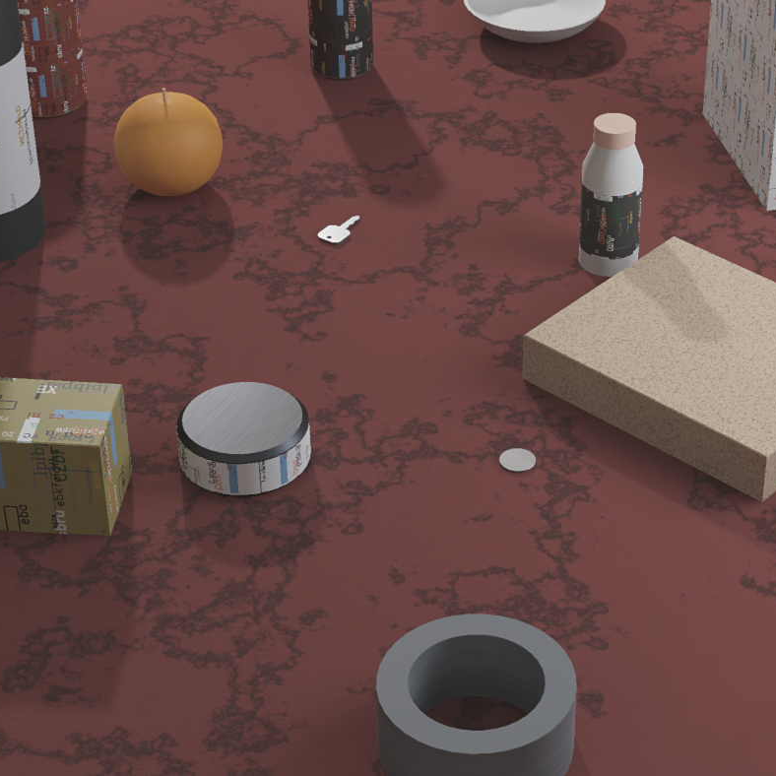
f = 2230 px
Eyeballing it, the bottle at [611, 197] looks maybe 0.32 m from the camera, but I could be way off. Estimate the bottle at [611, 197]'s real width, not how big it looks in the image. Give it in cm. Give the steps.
Distance from the camera ~ 161.3 cm
Opposite edges: (581, 193), (642, 196)
Apparent size = sqrt((642 - 581)**2 + (196 - 193)**2) = 61 px
True size = distance from the camera * apparent size / focal length = 161.3 * 61 / 2230 = 4.4 cm
